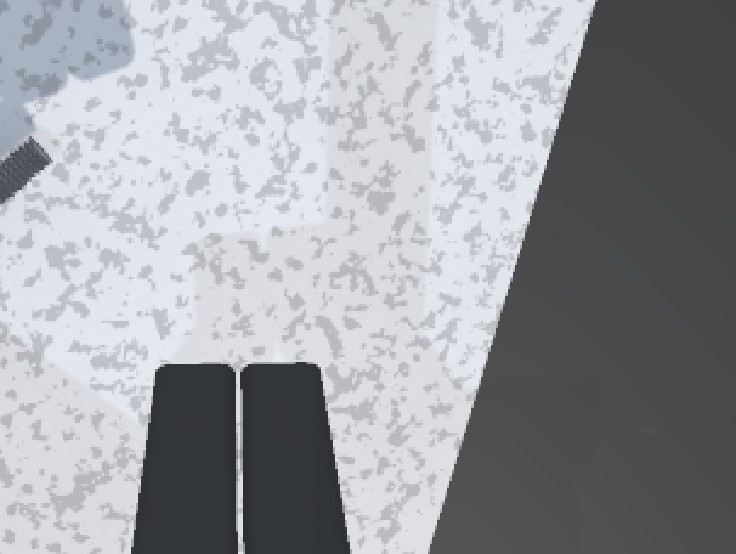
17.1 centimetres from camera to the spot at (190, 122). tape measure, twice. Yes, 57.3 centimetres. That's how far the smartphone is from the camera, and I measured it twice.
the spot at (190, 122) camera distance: 17.1 centimetres
